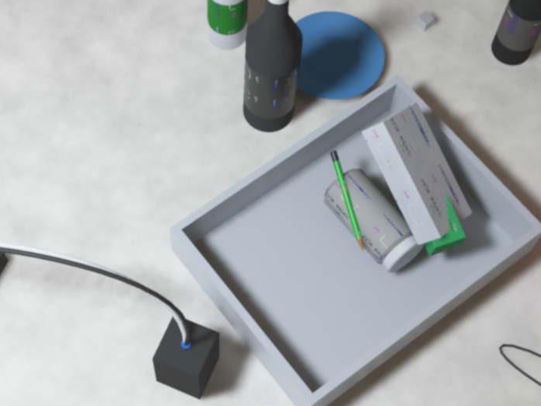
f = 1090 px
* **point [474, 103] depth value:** 1.63 m
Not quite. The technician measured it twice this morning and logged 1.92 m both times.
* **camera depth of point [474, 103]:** 1.92 m
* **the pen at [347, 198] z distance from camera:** 1.74 m
